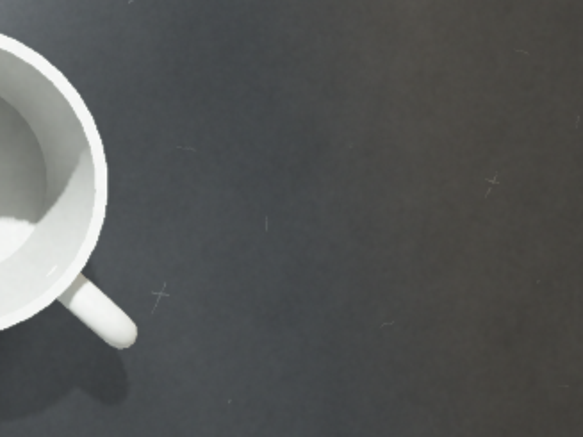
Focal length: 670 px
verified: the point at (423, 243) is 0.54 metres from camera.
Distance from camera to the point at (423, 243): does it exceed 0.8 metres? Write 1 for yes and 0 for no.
0

